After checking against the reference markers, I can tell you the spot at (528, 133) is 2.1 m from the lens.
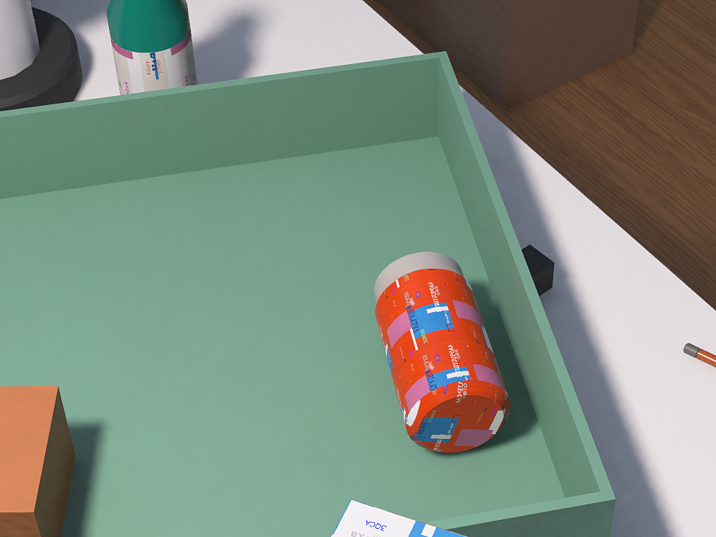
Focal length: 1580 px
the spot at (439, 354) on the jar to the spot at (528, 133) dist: 1.226 m.
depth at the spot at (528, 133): 2.1 m.
